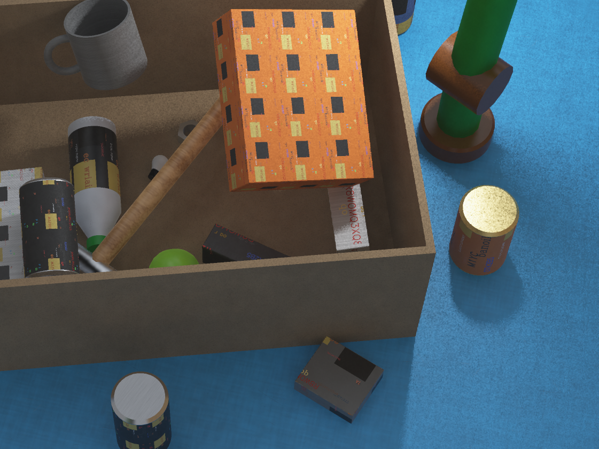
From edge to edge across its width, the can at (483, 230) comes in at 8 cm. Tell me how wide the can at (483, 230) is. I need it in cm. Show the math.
Physical span = 8.0 cm (your figure)
Answer: 8.0 cm
